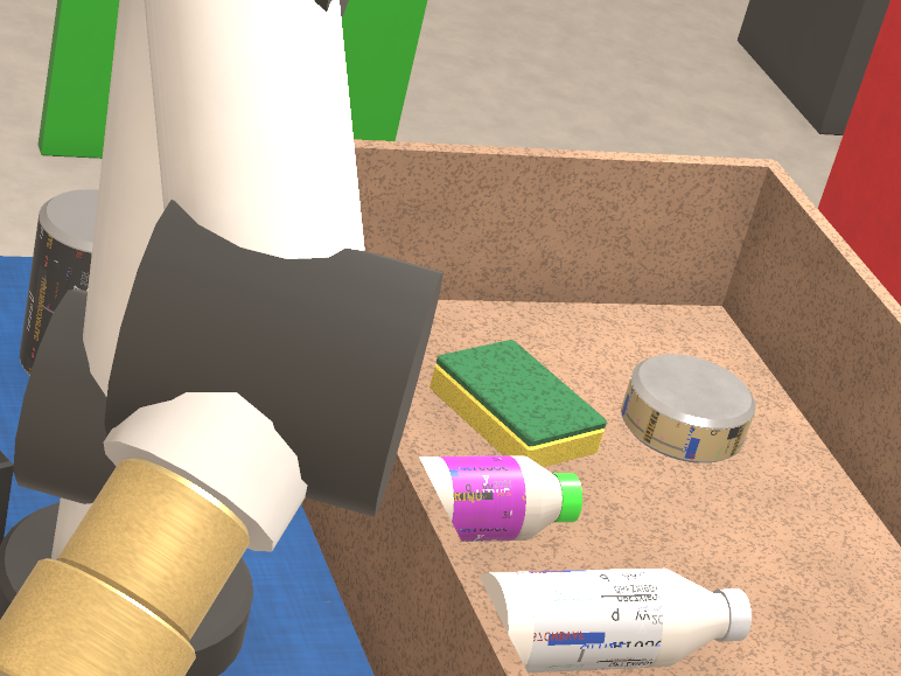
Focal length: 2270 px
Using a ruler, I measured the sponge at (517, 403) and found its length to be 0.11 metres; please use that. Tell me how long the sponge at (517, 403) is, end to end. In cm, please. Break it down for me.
Real size ≈ 11.0 cm (from the question)
Answer: 11.0 cm
